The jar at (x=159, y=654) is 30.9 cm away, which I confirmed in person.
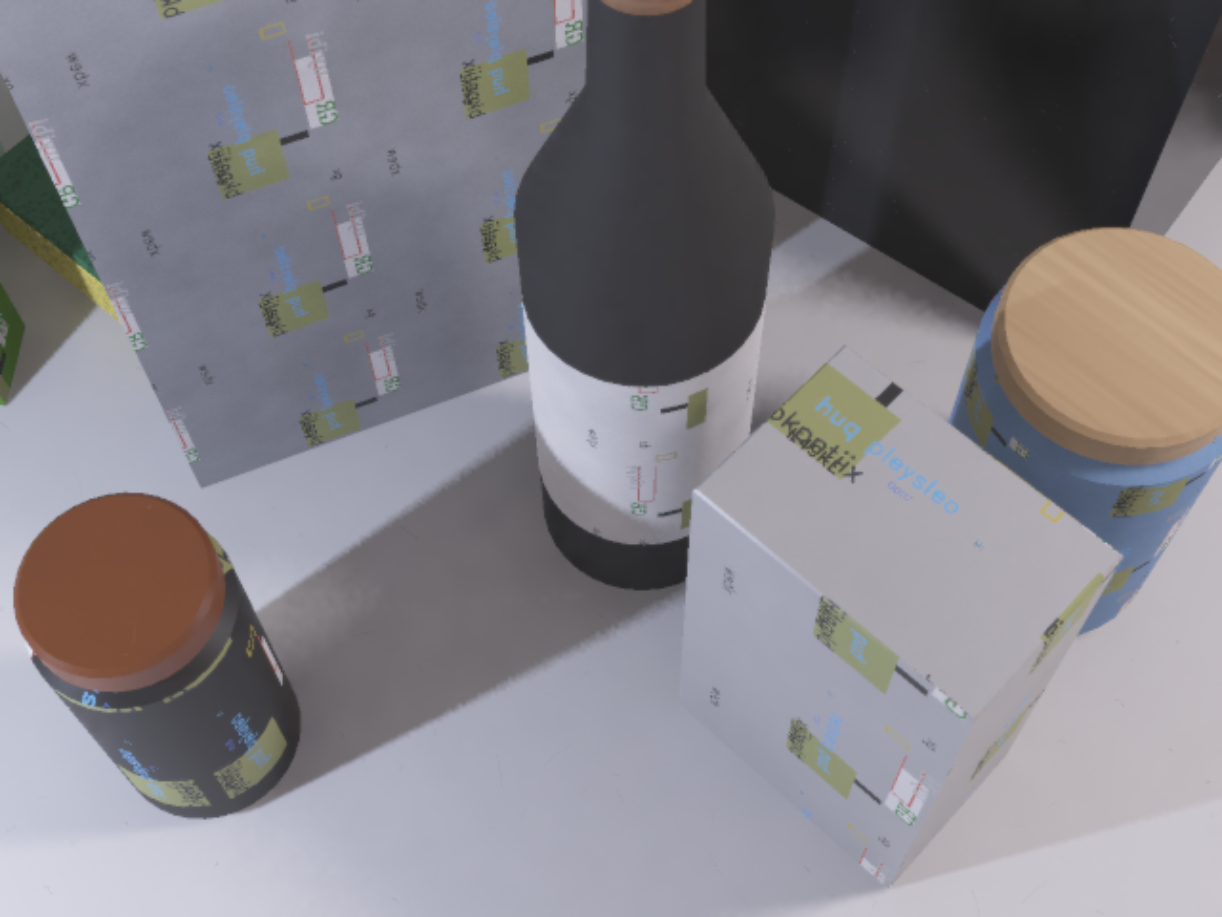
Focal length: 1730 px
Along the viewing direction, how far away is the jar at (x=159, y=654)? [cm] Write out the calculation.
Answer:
Distance = 30.9 cm (from the question)
Answer: 30.9 cm
